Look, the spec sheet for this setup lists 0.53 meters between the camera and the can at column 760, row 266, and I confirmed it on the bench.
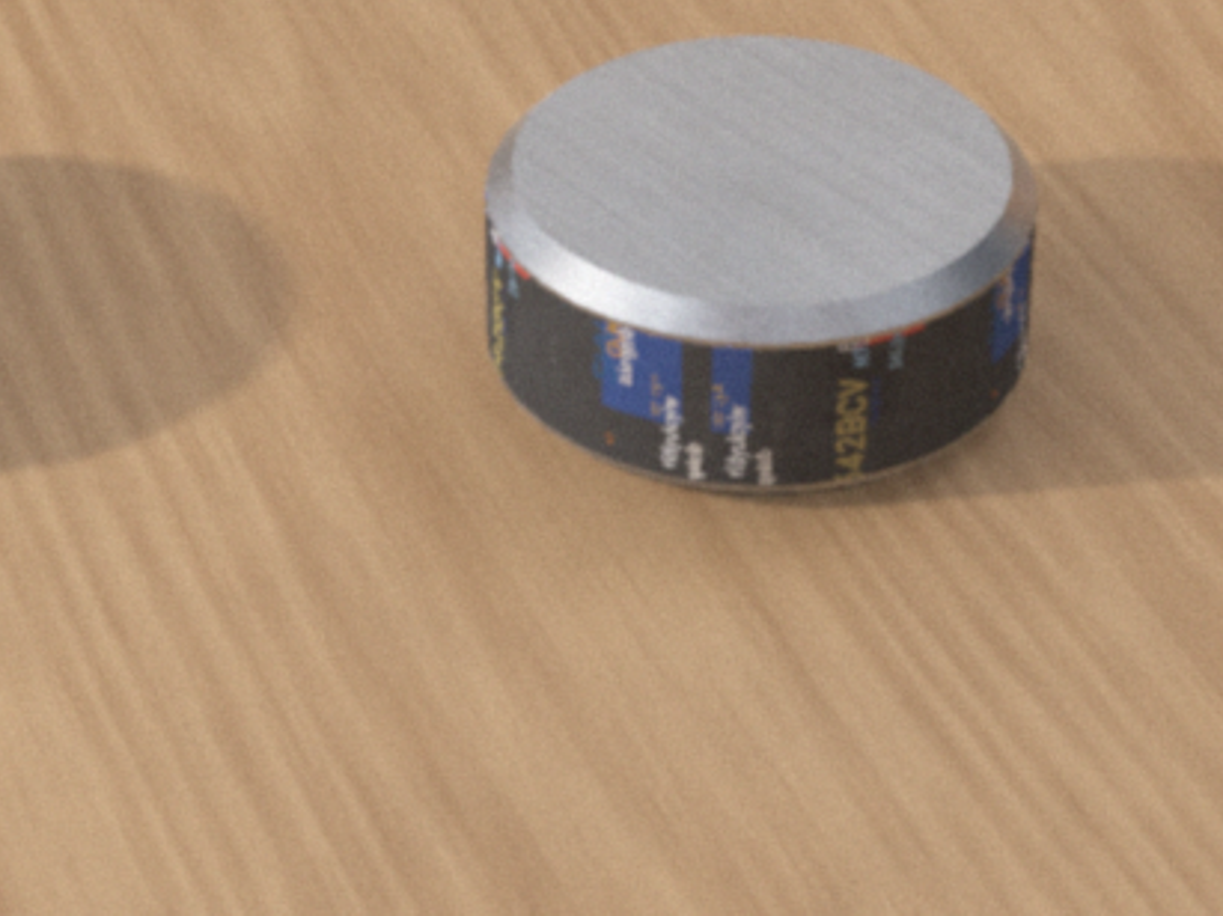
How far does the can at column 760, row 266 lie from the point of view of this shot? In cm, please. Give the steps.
Distance from the camera = 53.0 cm (your figure)
There's nothing to calculate: the depth is 53.0 cm.
